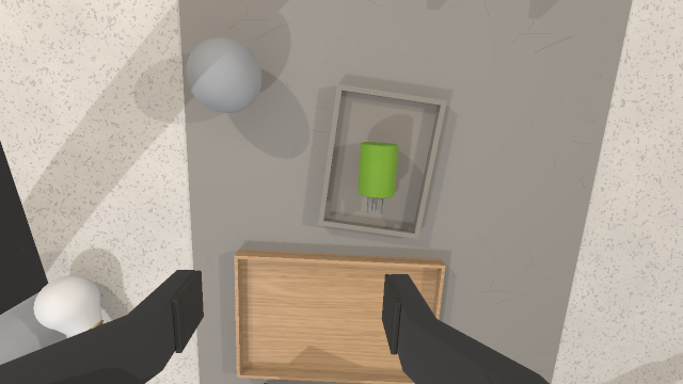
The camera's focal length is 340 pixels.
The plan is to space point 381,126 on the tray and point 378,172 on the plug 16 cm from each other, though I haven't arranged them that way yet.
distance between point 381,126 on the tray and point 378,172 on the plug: 5 cm
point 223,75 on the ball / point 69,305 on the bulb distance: 25 cm
